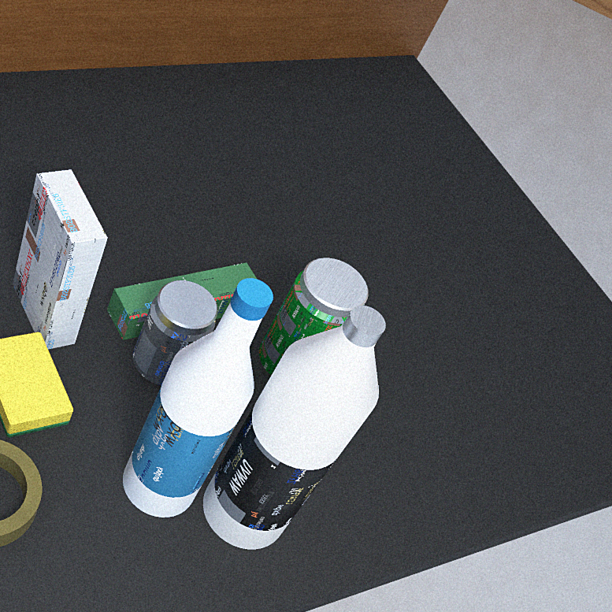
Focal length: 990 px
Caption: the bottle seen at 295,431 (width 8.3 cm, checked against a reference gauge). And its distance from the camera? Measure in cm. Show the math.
Real size ≈ 8.3 cm (your figure)
Edge pixels: (260, 396), (339, 454)
Size in the image = √((339 − 260)² + (454 − 396)²) = 98 px
Depth = focal length × real size / size in the image = 990 × 8.3 / 98 = 83.8 cm
